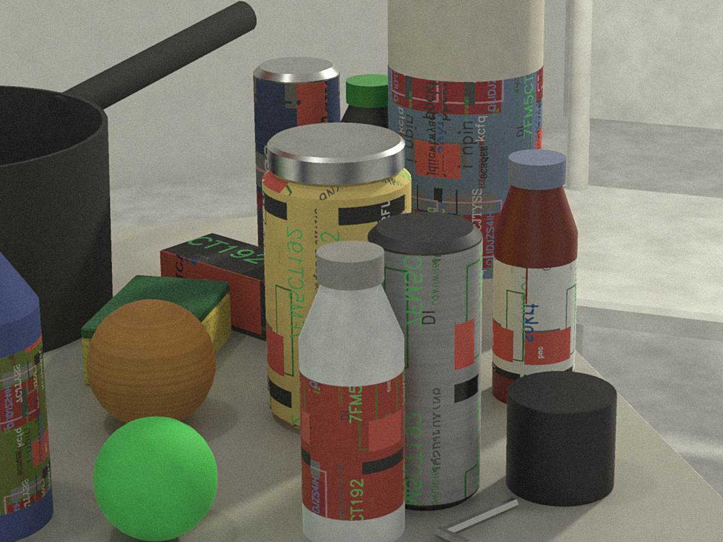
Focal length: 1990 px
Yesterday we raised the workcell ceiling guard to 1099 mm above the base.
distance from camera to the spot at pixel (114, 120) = 4069 mm.
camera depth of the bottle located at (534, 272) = 1027 mm.
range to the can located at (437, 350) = 909 mm.
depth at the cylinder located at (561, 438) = 930 mm.
